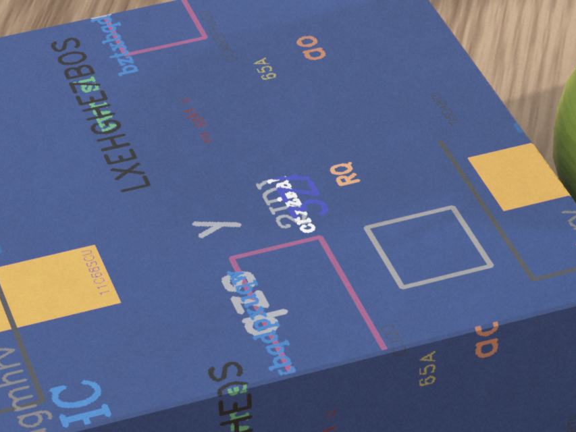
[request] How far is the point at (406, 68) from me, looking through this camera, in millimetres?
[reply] Approx. 727 millimetres.
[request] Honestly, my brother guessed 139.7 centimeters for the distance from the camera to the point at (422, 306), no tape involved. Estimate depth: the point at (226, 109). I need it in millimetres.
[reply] Approx. 713 millimetres.
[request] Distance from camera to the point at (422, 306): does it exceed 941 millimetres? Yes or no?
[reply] No.
